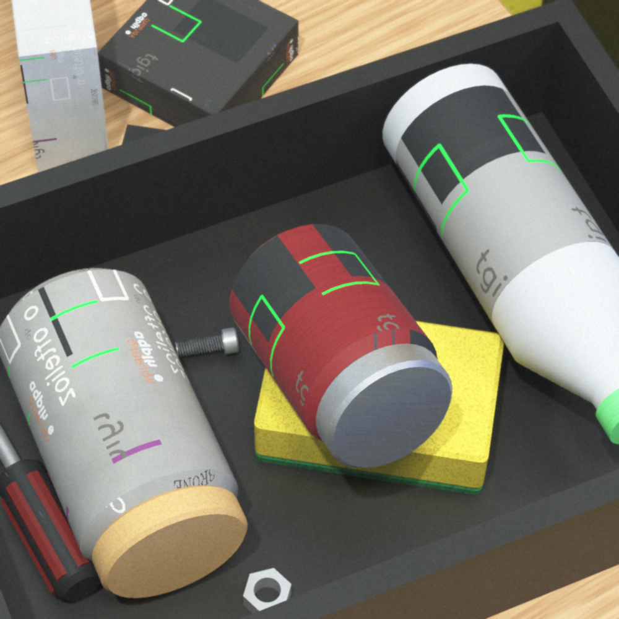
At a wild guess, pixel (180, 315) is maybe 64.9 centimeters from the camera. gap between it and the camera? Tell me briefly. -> I'd say 98 centimeters.
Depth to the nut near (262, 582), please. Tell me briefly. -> Roughly 89.6 centimeters.
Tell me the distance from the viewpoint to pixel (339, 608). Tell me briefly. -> It's roughly 81.8 centimeters from the lens.
